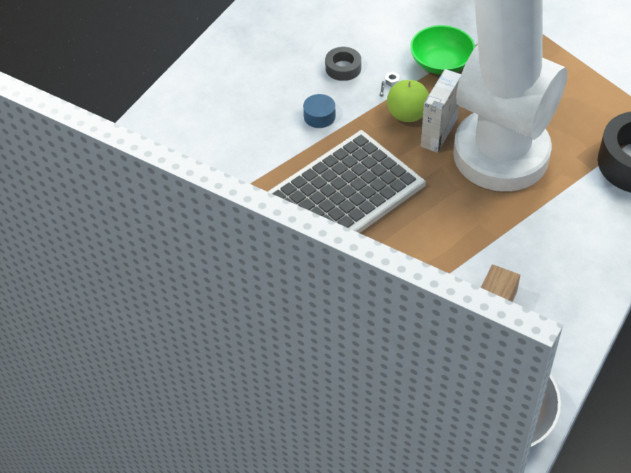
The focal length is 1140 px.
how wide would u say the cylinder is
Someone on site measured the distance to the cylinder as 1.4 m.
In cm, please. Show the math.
Depth ~ 140.0 cm (your figure)
Opposite edges: (303, 111), (335, 111)
Apparent span = 335 - 303 = 32 px
Real span = depth * apparent span / focal length = 140.0 * 32 / 1140 = 3.9 cm
